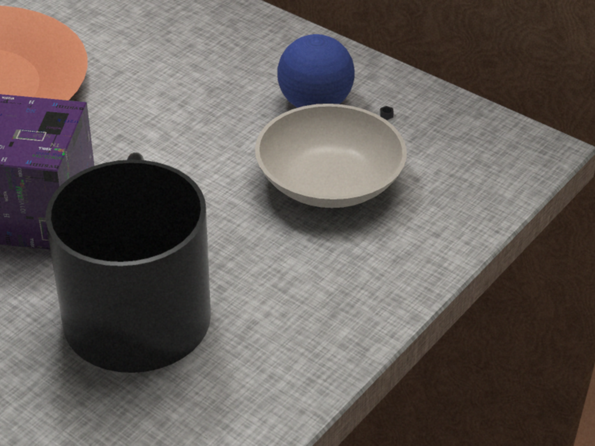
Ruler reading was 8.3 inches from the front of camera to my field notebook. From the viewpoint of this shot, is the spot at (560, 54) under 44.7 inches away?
Yes.
